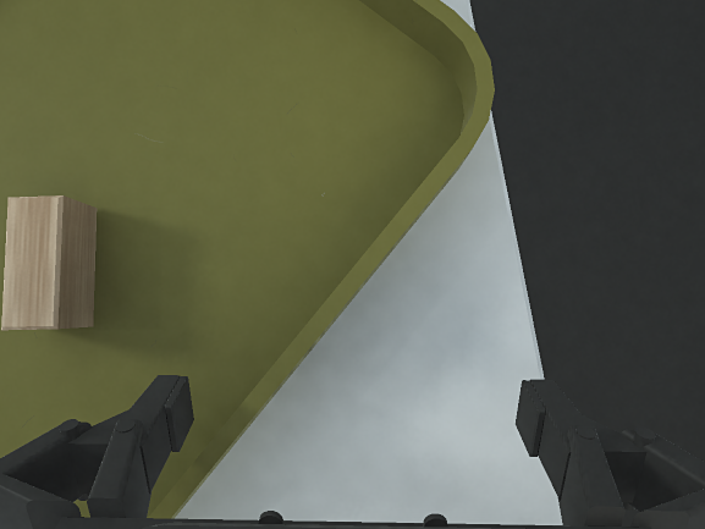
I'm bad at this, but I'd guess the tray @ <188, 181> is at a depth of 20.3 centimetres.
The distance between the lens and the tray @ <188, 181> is 18.4 centimetres.
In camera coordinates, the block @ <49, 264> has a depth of 15.9 centimetres.
